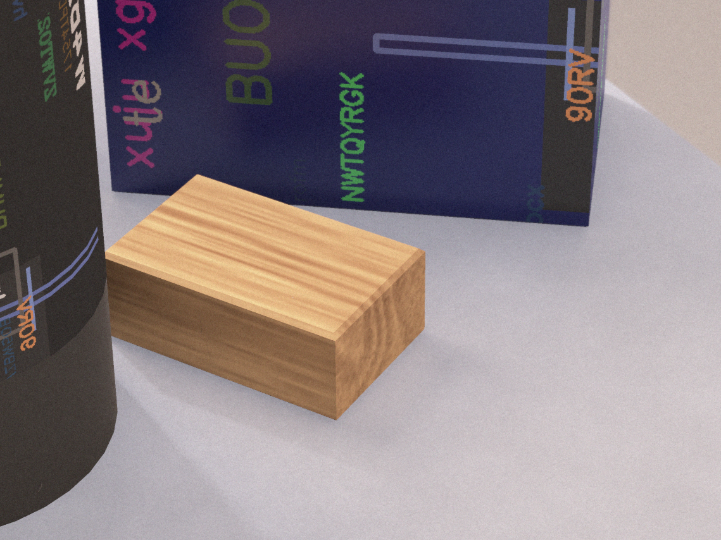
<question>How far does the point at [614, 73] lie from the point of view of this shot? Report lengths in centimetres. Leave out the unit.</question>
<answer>248.4</answer>
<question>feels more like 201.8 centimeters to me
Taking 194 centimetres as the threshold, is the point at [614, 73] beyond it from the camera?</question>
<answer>Yep.</answer>
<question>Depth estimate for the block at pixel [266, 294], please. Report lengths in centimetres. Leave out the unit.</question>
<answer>57.8</answer>
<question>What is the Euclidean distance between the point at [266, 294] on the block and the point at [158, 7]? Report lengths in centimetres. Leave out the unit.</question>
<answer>9.2</answer>
